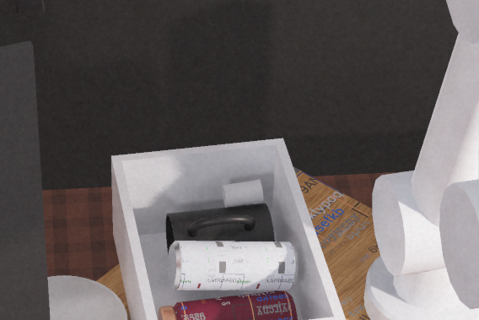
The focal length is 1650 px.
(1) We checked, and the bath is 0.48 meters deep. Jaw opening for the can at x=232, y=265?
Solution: Roughly 0.05 meters.
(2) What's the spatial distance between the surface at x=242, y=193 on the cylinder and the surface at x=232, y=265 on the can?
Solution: Roughly 0.13 meters.
